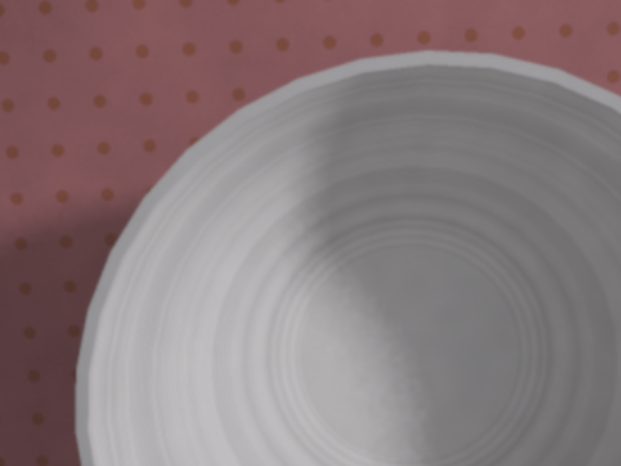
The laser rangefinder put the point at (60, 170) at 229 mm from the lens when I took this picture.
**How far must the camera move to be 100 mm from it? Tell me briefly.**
That would be 129 mm.

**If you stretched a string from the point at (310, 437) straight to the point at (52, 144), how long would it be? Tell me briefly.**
Measured point to point, the point at (310, 437) and the point at (52, 144) are 151 mm apart.

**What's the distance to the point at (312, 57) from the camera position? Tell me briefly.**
Measured from the camera, the point at (312, 57) is 221 mm away.

